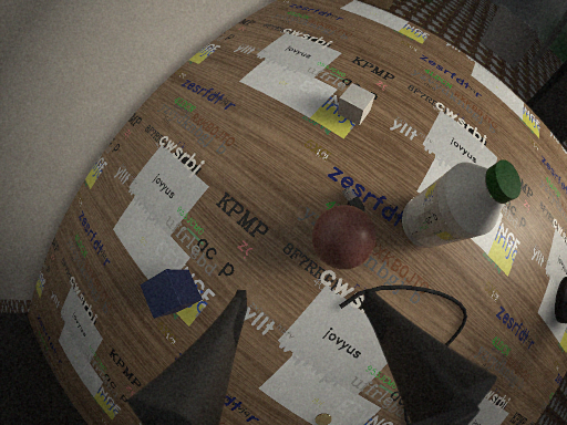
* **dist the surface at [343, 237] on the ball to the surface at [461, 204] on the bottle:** 4.2 inches
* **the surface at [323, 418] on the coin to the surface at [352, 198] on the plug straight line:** 11.2 inches
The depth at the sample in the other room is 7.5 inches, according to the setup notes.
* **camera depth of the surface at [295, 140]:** 12 inches
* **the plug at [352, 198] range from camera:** 10.4 inches
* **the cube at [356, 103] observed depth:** 10.5 inches
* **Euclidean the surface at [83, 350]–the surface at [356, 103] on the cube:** 24.2 inches
